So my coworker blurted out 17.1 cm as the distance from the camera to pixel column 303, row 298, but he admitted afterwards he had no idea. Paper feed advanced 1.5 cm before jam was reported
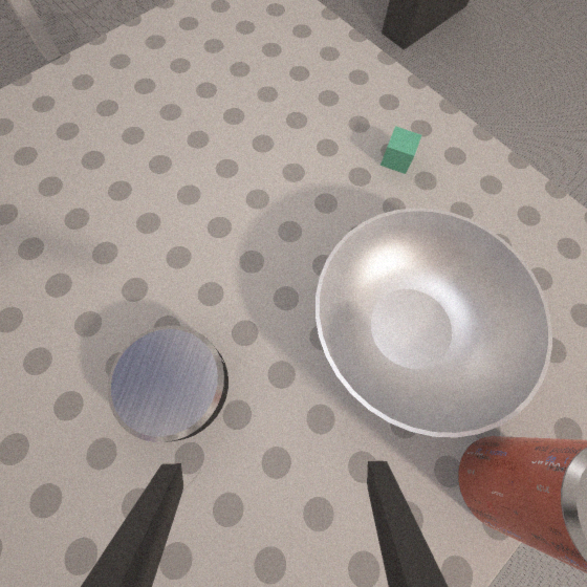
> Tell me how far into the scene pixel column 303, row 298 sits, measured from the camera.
~33.8 cm
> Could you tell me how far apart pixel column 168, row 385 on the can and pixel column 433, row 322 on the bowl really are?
~22.5 cm
